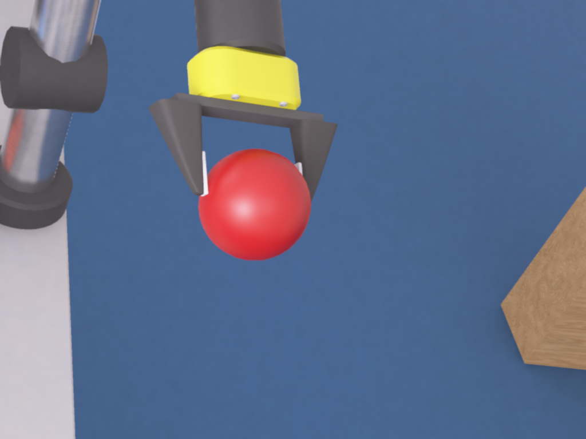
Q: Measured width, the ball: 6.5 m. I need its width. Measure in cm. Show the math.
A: 6.5 m can't be right, so I'll go by the picture.
Distance from the camera ≈ 62.7 cm
Endpoints: (198, 204), (310, 204)
Apparent size = 310 - 198 = 112 px
Focal length ≈ 1080 px
Physical size = distance from the camera · apparent size / focal length = 62.7 · 112 / 1080 = 6.5 cm
